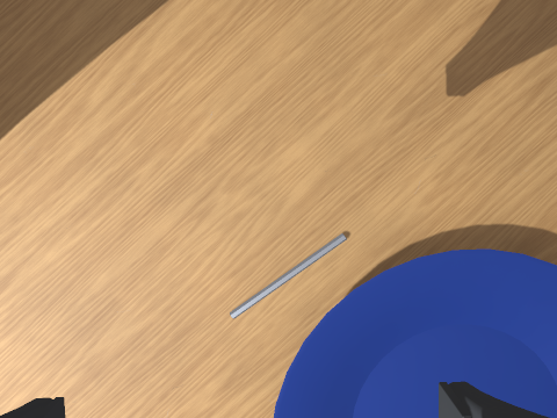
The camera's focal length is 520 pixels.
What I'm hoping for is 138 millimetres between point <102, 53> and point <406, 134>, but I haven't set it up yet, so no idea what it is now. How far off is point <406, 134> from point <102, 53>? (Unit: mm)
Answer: 180 millimetres
